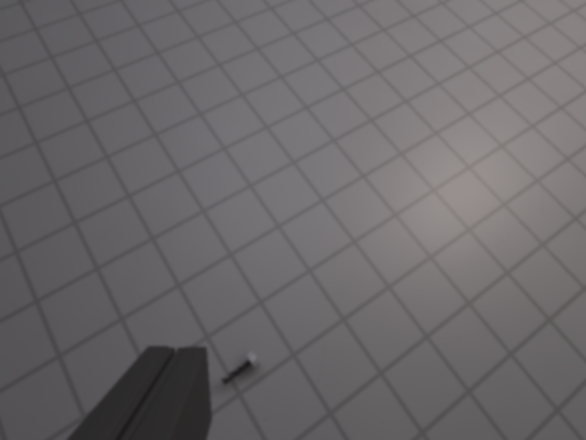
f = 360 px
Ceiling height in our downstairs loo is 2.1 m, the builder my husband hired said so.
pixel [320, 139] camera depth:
0.326 m
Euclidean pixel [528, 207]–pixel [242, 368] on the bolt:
0.272 m
